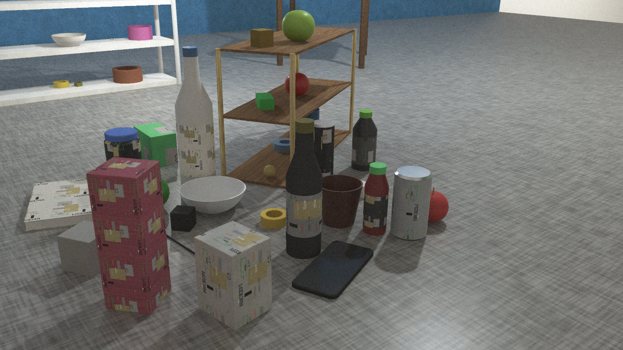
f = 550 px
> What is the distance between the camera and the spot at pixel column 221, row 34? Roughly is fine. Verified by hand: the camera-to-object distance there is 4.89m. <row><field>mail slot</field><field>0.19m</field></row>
4.89m
